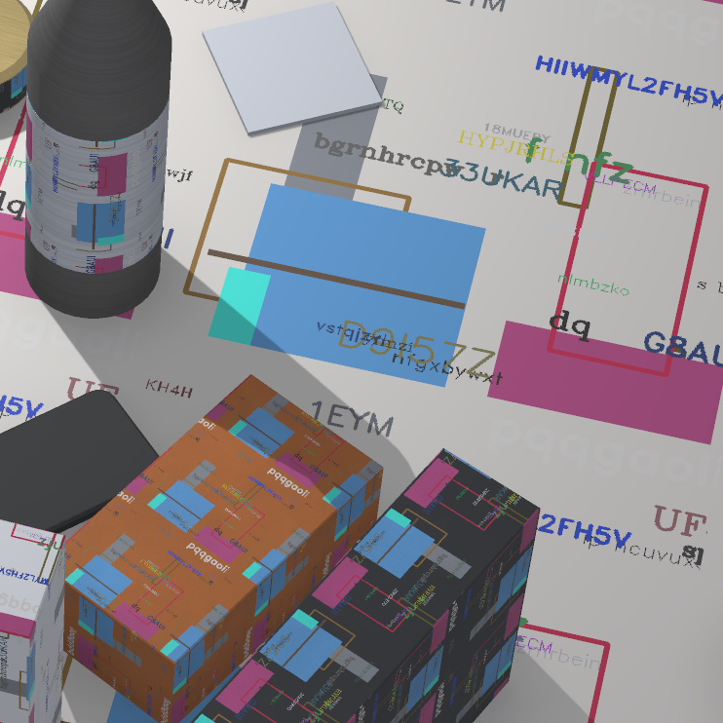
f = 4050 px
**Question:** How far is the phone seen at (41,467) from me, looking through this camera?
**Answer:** Seen from the camera, the phone seen at (41,467) lies at a depth of 2.17 m.

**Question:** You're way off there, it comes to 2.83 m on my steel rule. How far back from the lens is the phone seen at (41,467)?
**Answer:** The phone seen at (41,467) is at a depth of 2.83 m.

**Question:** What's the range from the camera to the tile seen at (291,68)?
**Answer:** The distance between the lens and the tile seen at (291,68) is 3.08 m.

